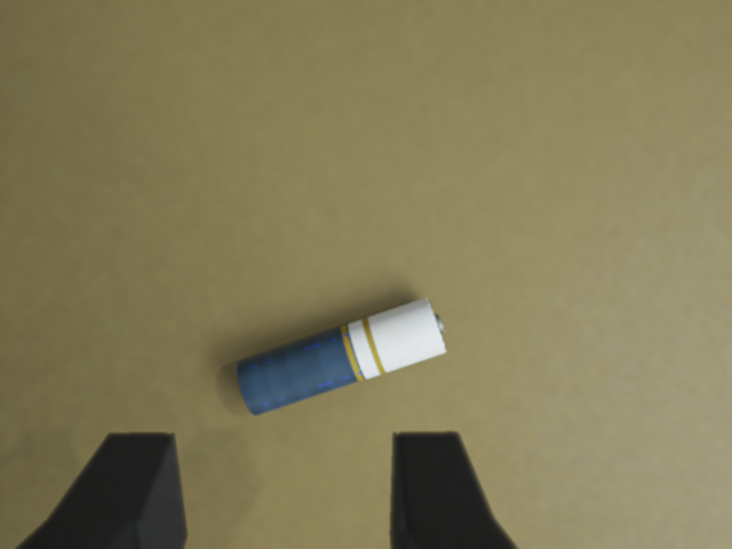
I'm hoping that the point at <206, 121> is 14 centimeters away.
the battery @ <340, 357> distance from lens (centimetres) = 16.1
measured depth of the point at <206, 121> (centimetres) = 17.9
